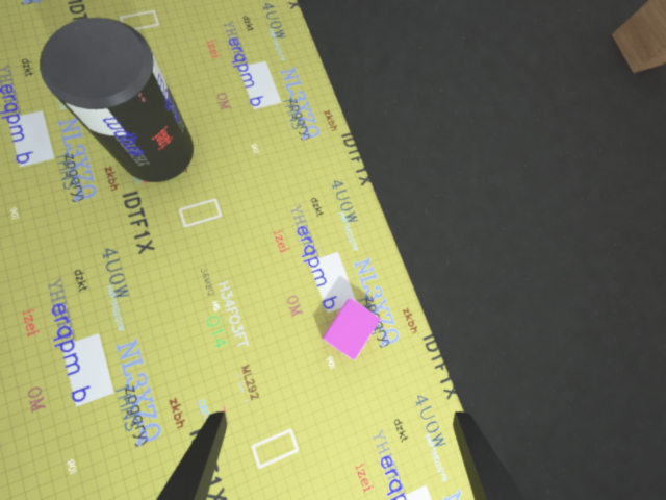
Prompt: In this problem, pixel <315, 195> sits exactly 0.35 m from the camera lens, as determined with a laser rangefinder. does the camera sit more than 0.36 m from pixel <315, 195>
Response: no

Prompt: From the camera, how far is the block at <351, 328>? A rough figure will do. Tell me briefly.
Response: 0.31 m from the camera.

